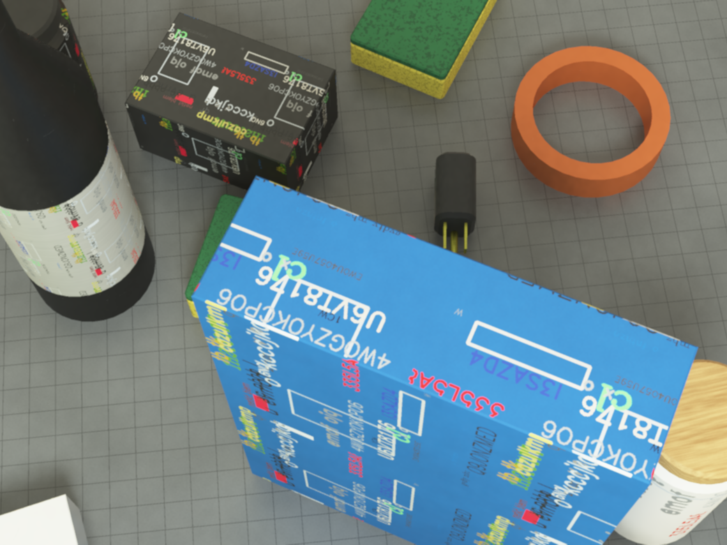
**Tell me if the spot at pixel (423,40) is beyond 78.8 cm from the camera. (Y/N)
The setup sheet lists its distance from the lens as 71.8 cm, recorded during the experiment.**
N

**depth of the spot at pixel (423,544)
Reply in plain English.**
61.7 cm.

